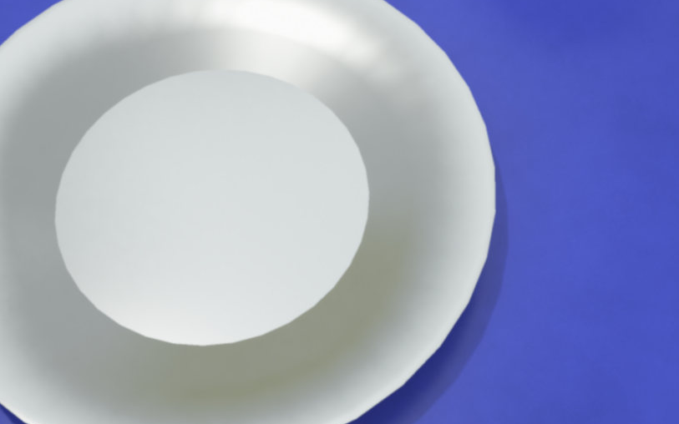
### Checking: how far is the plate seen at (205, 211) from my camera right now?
33.2cm

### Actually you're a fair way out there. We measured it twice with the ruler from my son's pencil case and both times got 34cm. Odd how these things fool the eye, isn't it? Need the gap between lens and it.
34cm

